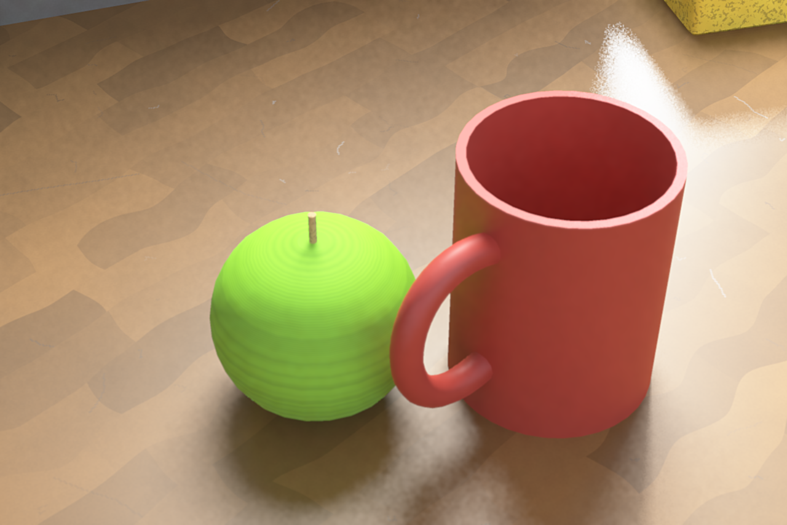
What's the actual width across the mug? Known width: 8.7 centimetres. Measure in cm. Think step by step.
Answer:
Actual span ≈ 8.7 cm (given)
No estimate is needed, so the answer is 8.7 cm.
